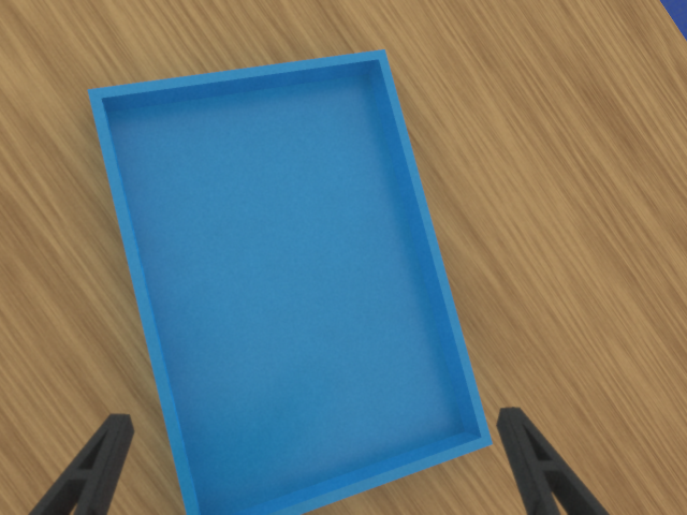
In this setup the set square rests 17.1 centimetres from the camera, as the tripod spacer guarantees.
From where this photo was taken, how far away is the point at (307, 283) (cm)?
23.9 centimetres

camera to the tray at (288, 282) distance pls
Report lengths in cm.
23.7 centimetres

